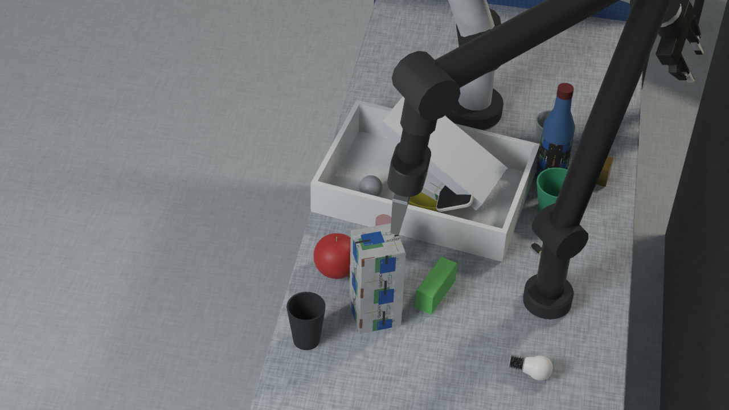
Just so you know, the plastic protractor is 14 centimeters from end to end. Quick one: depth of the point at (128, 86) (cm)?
I'd say 381 centimeters.
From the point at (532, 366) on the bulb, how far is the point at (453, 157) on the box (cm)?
45 centimeters or so.
